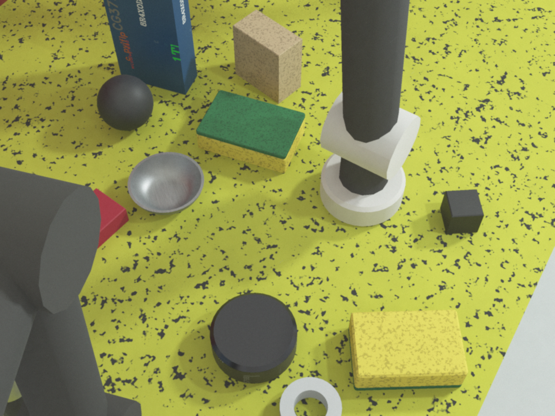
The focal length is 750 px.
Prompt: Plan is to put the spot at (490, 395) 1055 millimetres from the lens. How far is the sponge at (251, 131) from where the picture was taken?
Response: 869 millimetres

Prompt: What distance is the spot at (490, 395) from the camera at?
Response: 1375 millimetres

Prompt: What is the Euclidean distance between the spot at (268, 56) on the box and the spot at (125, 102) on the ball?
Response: 177 millimetres

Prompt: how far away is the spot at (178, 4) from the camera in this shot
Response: 843 millimetres

